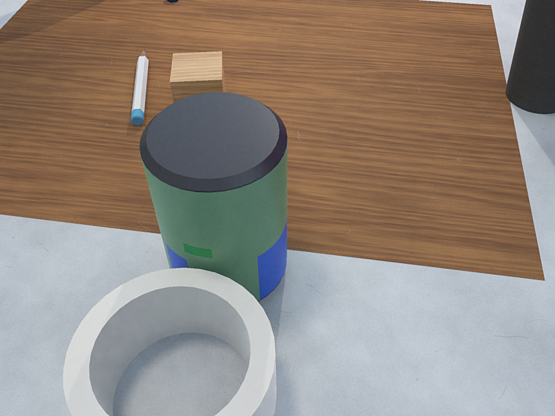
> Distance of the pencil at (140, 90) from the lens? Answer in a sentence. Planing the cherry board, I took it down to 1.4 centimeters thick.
The camera is separated from the pencil at (140, 90) by 46.7 centimeters.
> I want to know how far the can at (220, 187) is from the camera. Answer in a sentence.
Measured from the camera, the can at (220, 187) is 25.4 centimeters away.
